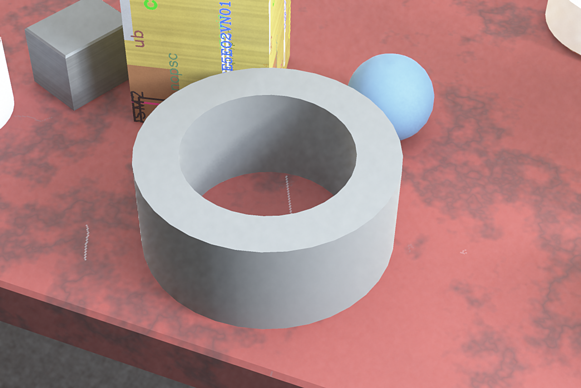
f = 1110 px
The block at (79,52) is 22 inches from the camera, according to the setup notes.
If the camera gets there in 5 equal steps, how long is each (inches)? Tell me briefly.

That comes to 4.4 inches.

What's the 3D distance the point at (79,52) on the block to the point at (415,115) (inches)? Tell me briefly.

6.8 inches

